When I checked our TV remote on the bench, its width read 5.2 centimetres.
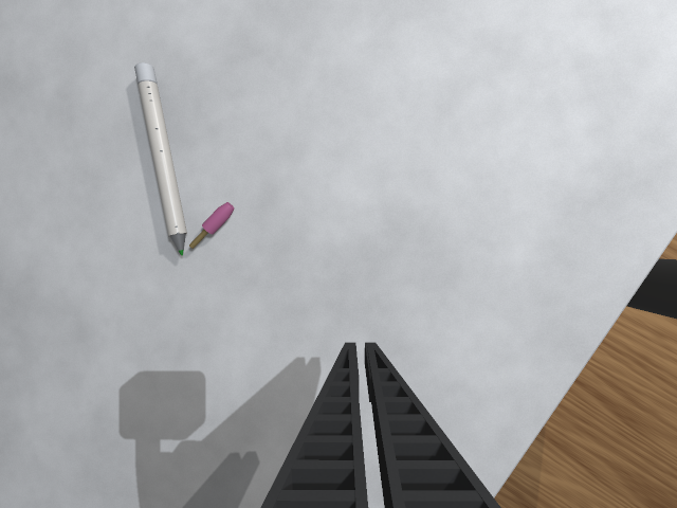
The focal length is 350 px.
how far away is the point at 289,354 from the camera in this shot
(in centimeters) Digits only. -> 25.1
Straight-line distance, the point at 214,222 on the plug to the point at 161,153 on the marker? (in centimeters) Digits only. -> 6.1
